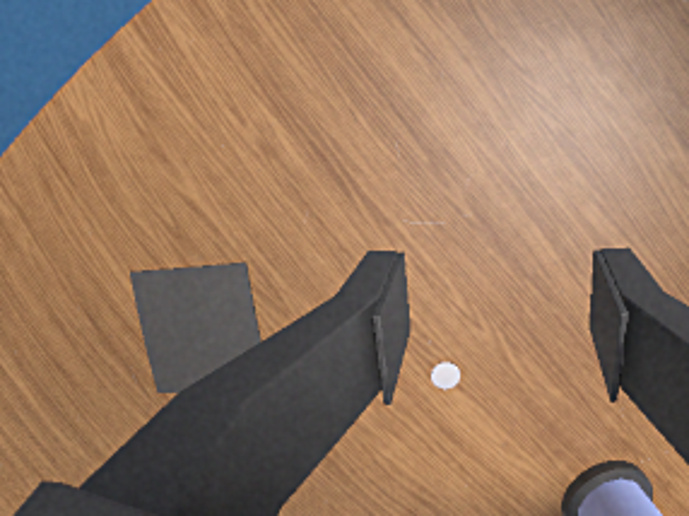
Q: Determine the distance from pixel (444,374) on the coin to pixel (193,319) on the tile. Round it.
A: 21 centimetres
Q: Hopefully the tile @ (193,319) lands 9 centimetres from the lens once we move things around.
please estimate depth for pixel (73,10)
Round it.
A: 129 centimetres
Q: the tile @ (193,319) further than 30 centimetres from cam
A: yes
